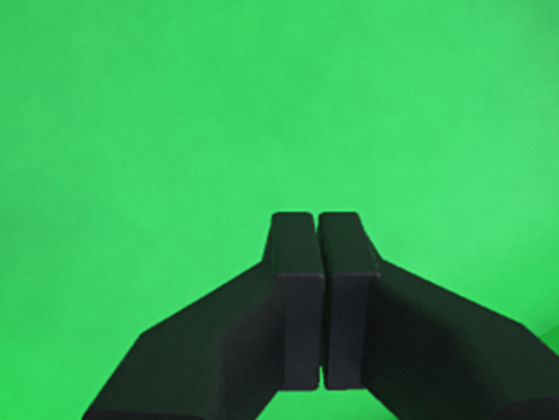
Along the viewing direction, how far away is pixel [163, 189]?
190 millimetres
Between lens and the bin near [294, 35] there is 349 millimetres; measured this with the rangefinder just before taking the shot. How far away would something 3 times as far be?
1047 millimetres
